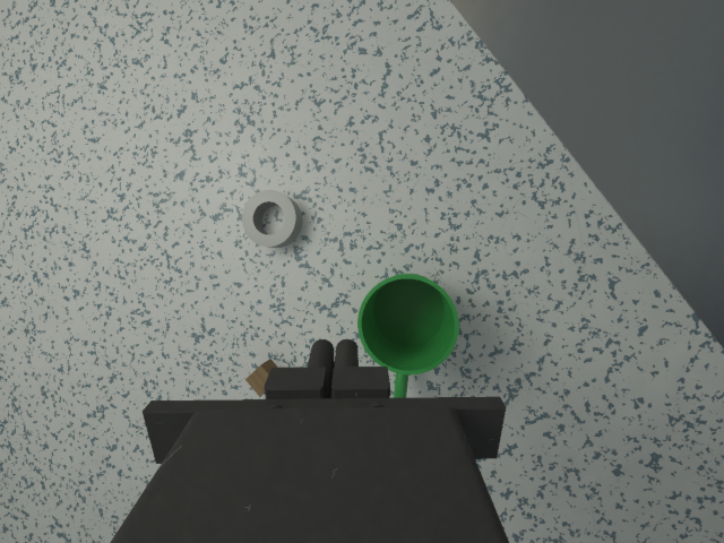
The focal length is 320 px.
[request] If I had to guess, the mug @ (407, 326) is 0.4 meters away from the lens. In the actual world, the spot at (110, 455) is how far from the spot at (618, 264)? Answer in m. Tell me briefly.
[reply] About 0.554 meters apart.
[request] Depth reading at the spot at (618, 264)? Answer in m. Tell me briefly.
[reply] It's roughly 0.275 meters from the lens.
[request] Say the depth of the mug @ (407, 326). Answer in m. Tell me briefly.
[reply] The depth is 0.299 meters.
